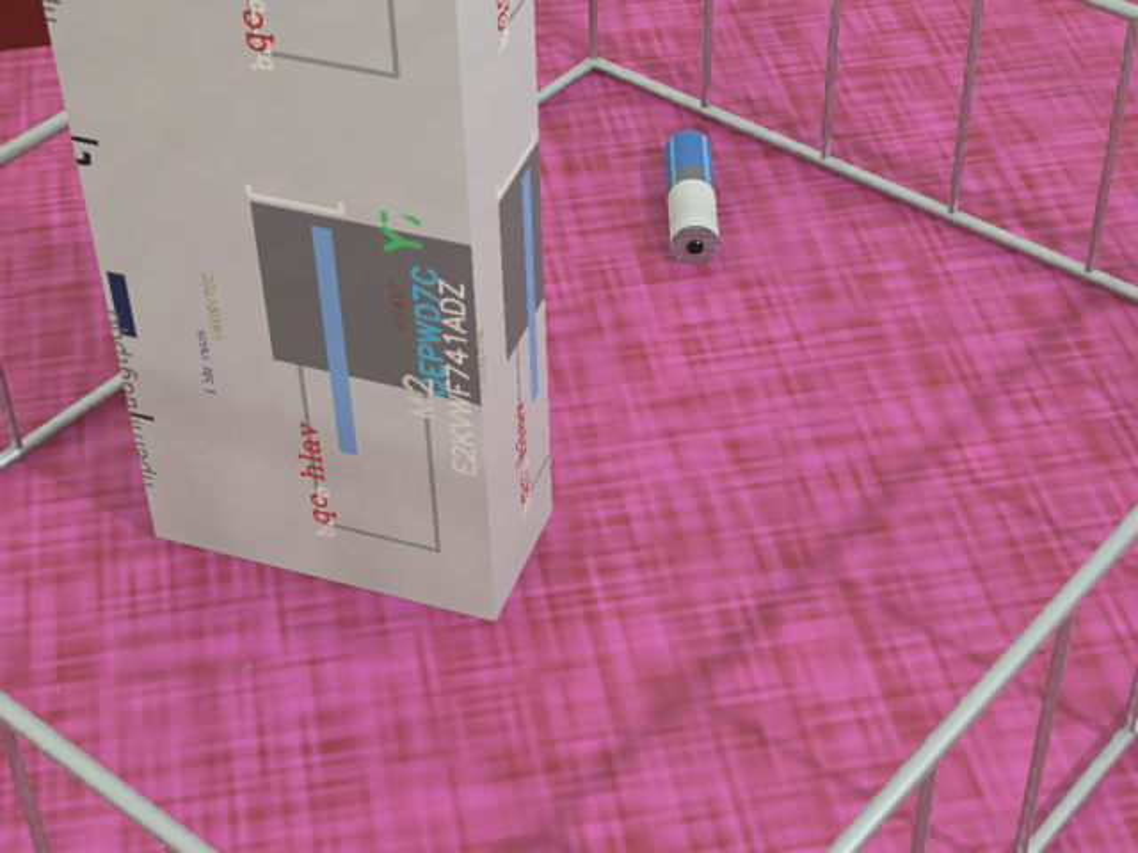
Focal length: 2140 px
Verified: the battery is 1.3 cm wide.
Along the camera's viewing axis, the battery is 62.3 cm out.
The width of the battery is 1.3 cm.
